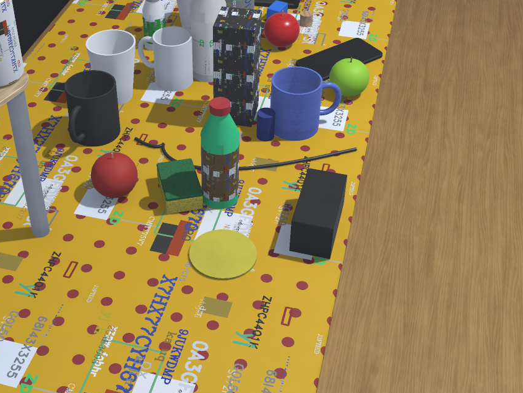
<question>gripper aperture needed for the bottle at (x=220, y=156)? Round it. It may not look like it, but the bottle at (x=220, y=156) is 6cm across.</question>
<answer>6cm</answer>
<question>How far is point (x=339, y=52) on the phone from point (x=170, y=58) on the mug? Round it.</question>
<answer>37cm</answer>
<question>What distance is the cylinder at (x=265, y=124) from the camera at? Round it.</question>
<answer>147cm</answer>
